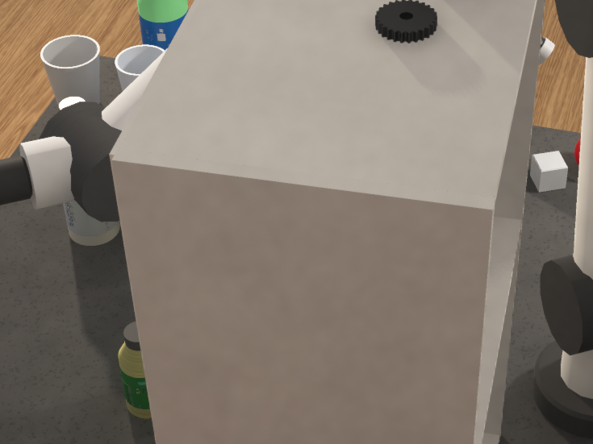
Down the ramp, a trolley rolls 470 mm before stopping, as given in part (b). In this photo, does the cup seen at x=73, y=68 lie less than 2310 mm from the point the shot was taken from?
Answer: Yes
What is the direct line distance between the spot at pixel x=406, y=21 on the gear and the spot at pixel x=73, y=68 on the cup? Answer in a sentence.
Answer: The straight-line distance between the spot at pixel x=406, y=21 on the gear and the spot at pixel x=73, y=68 on the cup is 960 mm.
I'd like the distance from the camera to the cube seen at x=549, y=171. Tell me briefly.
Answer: The cube seen at x=549, y=171 sits 1676 mm from the camera.
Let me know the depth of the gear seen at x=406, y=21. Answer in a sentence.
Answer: Along the camera's viewing axis, the gear seen at x=406, y=21 is 893 mm out.
